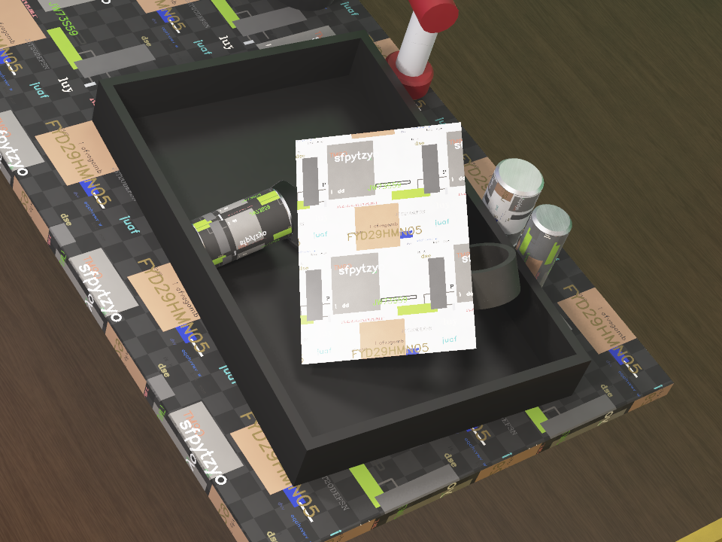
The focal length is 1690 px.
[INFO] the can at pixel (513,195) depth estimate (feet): 7.1
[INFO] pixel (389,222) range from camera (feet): 6.8
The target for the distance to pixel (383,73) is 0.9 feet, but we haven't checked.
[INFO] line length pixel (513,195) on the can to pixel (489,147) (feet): 5.2
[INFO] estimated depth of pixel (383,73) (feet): 7.6
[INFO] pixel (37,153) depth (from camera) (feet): 7.1
